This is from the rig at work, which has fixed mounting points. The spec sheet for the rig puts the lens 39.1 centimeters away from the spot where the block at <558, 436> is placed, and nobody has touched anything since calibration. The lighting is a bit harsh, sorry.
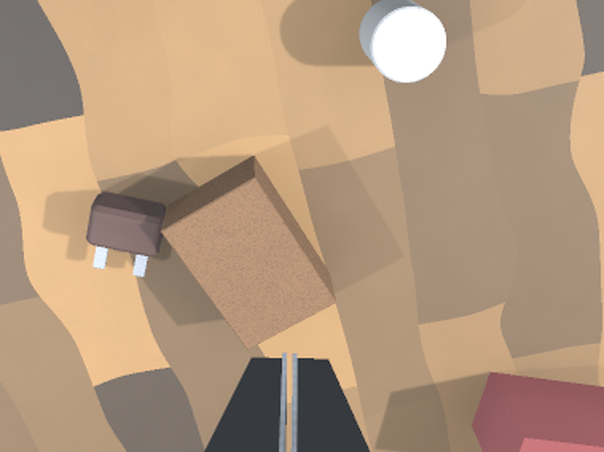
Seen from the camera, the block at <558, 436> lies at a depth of 39.1 centimeters.
